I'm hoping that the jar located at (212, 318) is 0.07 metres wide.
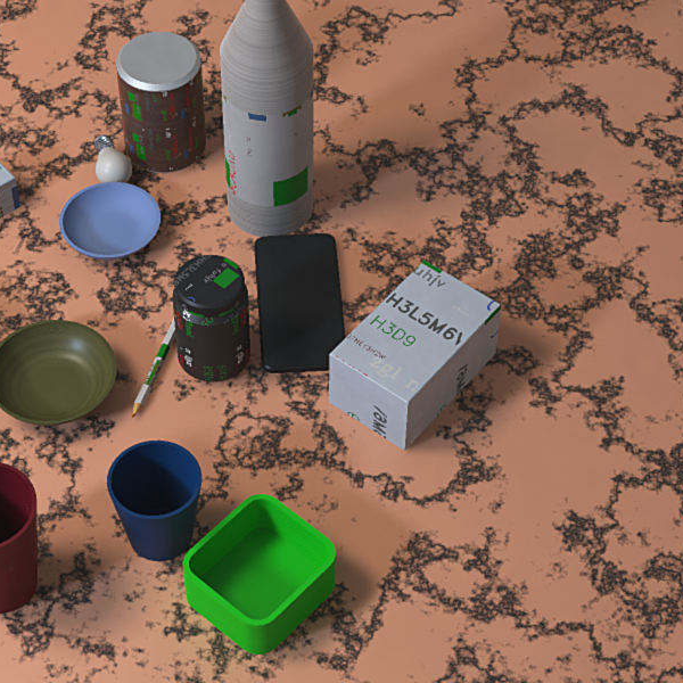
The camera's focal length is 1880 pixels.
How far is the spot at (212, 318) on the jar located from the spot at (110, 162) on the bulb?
around 0.25 metres
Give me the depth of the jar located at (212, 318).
around 1.48 metres
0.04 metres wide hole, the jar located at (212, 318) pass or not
no
